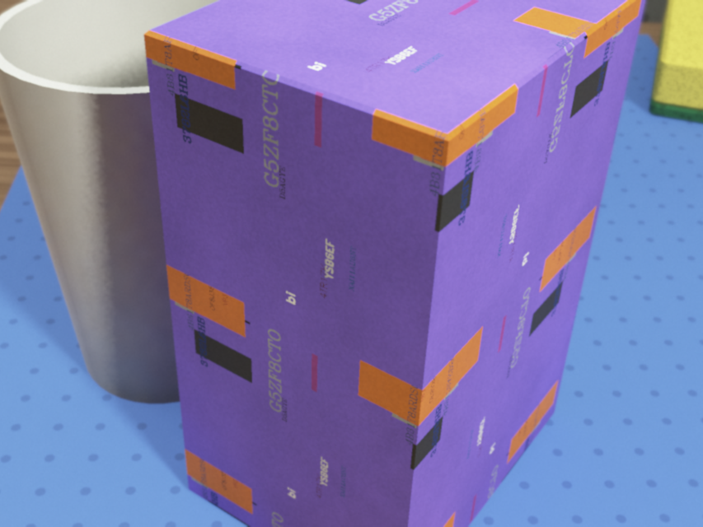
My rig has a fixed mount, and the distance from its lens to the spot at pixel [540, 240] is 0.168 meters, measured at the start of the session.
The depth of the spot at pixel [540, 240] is 0.168 meters.
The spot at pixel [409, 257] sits 0.134 meters from the camera.
